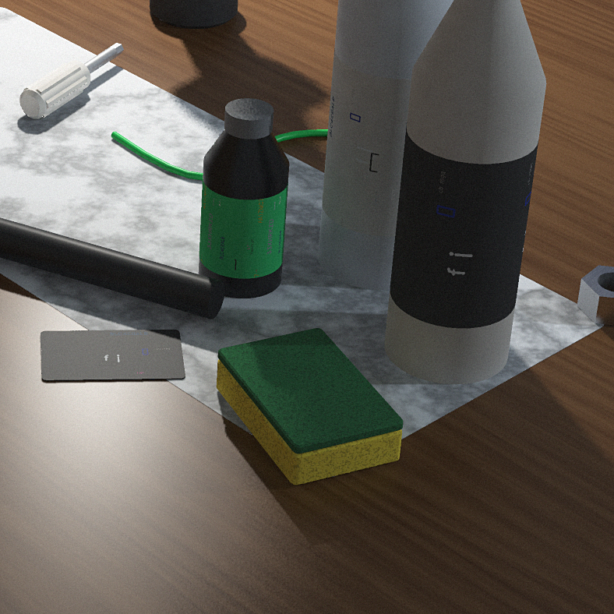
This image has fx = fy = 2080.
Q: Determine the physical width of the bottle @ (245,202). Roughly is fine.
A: 5 centimeters
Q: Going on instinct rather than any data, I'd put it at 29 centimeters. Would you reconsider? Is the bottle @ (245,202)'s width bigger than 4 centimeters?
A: yes
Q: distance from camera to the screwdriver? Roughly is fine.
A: 153 centimeters
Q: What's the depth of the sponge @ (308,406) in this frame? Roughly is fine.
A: 118 centimeters
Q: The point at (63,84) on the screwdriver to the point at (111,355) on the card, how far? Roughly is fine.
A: 33 centimeters
